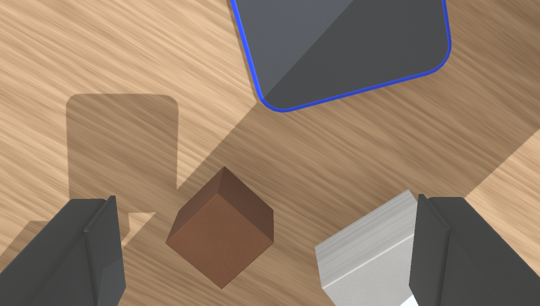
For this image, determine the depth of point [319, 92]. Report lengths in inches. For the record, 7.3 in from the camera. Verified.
7.3 in.
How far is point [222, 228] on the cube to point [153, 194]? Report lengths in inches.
1.8 in.
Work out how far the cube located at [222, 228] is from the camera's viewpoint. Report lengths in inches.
7.1 in.
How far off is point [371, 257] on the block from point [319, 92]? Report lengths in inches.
2.6 in.
